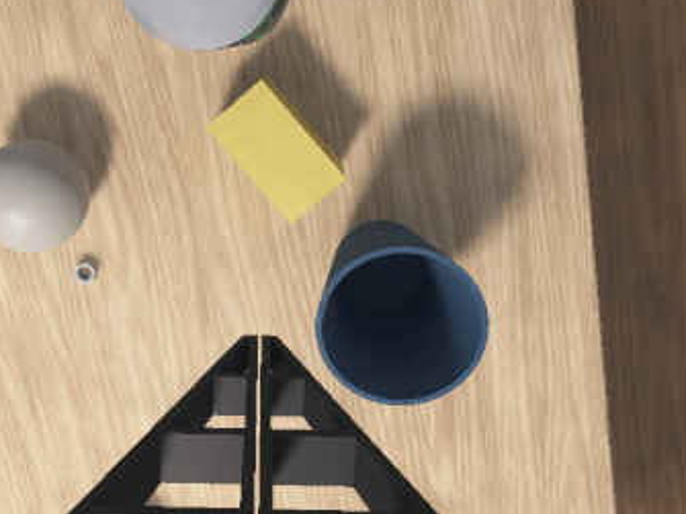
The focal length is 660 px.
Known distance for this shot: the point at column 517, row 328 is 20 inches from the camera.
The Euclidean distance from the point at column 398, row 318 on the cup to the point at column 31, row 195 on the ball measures 10.1 inches.
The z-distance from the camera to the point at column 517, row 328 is 20 inches.
